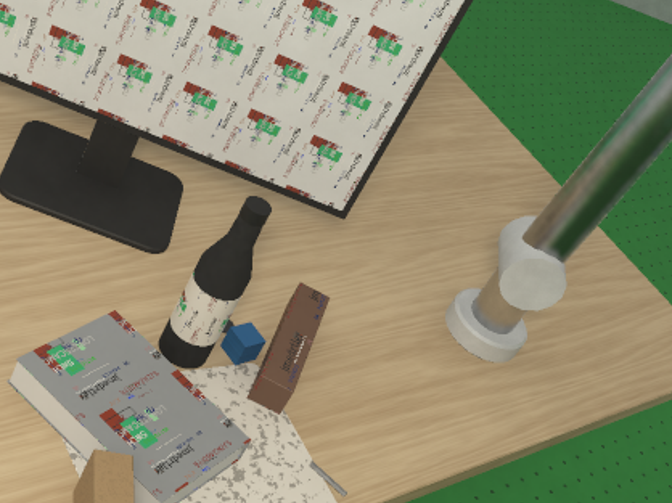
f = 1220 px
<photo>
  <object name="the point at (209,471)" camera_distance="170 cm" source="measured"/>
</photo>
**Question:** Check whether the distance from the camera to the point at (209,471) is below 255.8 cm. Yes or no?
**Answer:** Yes.

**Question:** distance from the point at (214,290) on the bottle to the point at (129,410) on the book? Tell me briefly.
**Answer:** I get 21.2 cm.

